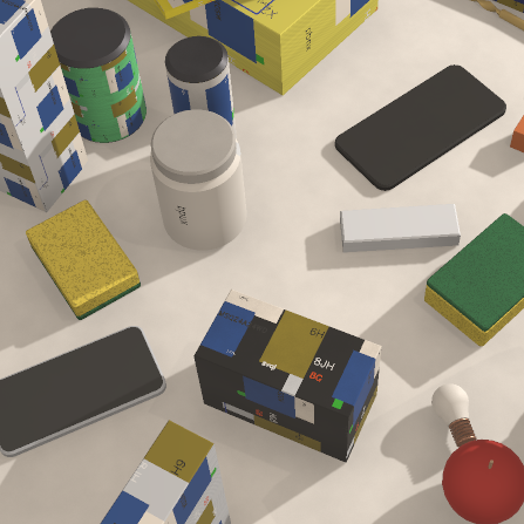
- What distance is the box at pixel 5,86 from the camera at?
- 0.828 m.
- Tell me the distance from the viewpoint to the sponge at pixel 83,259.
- 0.902 m.
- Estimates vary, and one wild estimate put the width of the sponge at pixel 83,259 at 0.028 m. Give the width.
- 0.064 m.
